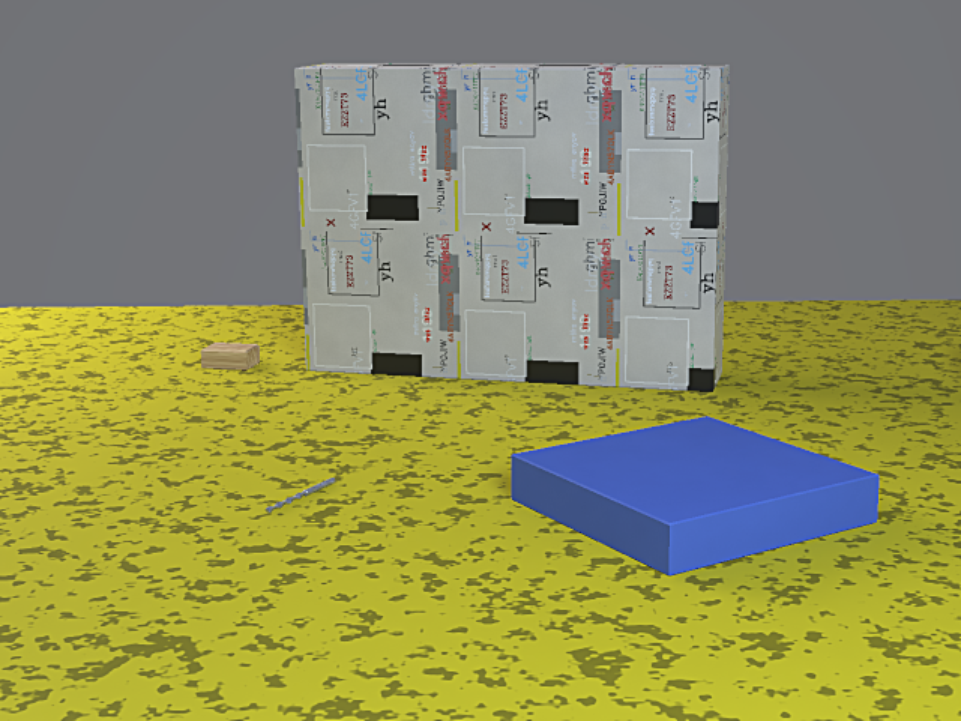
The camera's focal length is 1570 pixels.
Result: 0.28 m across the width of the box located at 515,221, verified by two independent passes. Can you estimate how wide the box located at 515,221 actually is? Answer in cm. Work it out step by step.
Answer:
Actual span ≈ 28.0 cm (from the question)
There's nothing to calculate: the width is 28.0 cm.
